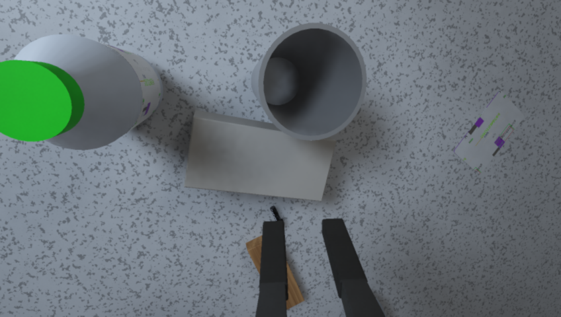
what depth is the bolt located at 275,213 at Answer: 30.6 cm
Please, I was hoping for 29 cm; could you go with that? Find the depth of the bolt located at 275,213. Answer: 30.6 cm
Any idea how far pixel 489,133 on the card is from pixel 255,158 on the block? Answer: 28.8 cm
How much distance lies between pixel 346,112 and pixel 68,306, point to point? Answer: 31.4 cm
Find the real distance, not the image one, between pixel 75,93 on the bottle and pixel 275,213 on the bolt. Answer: 21.8 cm
